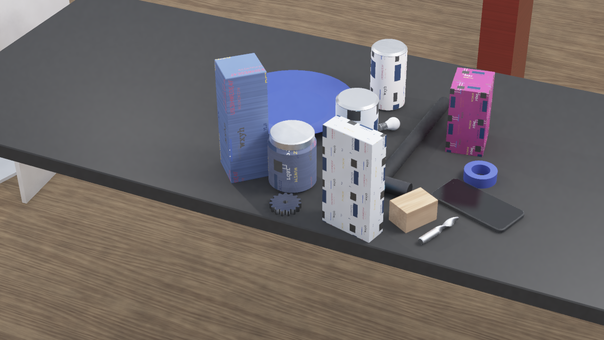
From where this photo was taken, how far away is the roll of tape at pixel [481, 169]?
181 cm
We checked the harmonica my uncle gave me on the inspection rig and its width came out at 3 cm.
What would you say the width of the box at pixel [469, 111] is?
7 cm
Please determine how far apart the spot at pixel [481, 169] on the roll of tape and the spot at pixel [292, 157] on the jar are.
33 cm
